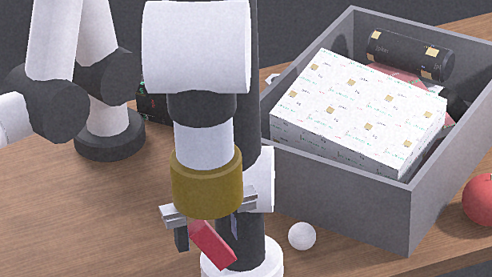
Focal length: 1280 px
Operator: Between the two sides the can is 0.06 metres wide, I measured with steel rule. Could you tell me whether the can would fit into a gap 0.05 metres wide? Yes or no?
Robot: no
